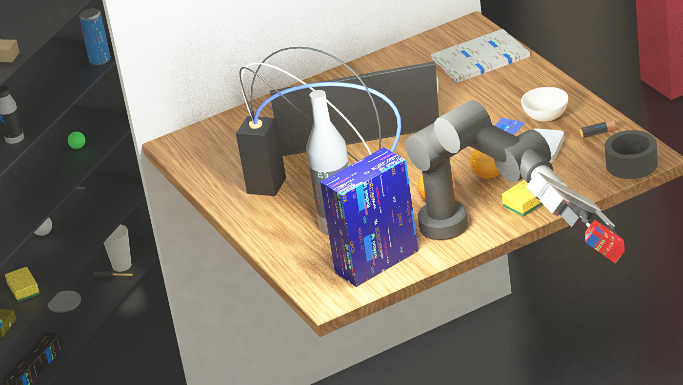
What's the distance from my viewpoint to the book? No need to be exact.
4.6 m.
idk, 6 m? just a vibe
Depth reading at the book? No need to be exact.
4.6 m.
